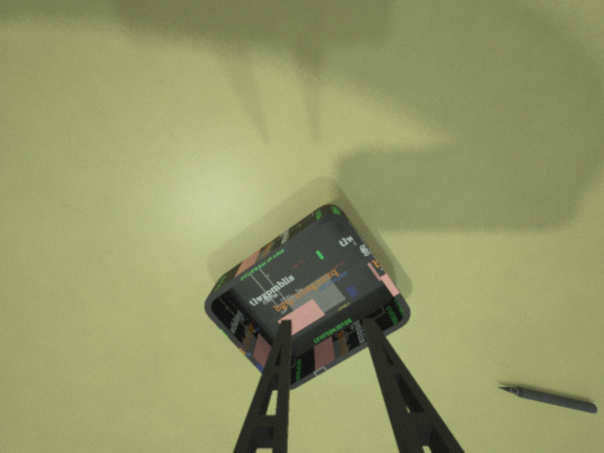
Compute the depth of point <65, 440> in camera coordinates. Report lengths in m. Around 0.276 m
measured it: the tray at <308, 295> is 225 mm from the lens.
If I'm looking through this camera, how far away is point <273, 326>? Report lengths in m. Around 0.233 m
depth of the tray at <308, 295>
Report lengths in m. 0.225 m
